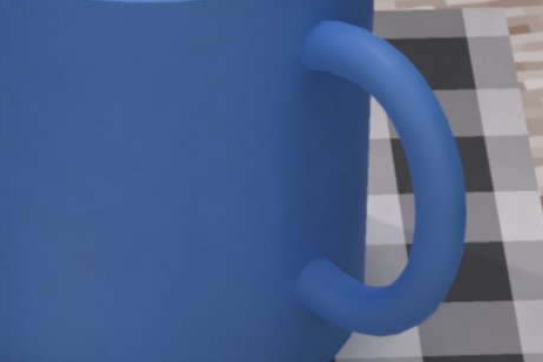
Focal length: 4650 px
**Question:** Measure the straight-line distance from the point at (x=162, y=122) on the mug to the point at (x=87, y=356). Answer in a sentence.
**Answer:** The 3D distance between the point at (x=162, y=122) on the mug and the point at (x=87, y=356) comes to 6 centimetres.

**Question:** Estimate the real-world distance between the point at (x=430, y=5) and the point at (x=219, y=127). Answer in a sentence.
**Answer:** The Euclidean distance from the point at (x=430, y=5) to the point at (x=219, y=127) measures 158 centimetres.

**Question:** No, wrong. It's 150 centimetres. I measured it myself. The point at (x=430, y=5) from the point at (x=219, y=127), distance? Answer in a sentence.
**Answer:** Measured in 3D, the distance from the point at (x=430, y=5) to the point at (x=219, y=127) is 150 centimetres.

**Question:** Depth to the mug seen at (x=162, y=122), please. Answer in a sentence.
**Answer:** The camera sees the mug seen at (x=162, y=122) at a depth of 84.8 centimetres.

